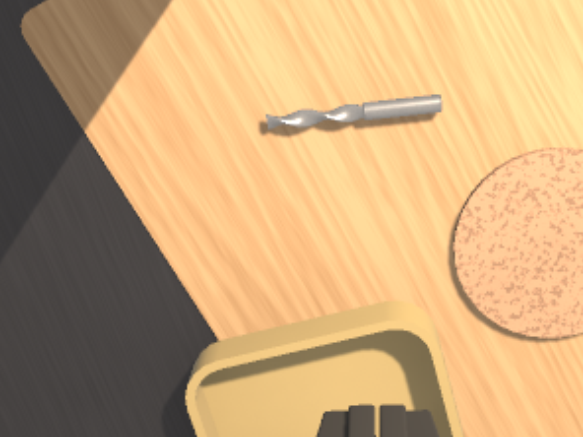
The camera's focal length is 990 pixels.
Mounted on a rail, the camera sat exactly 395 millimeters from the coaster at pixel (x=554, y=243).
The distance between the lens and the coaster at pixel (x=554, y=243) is 395 millimeters.
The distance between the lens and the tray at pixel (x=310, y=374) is 423 millimeters.
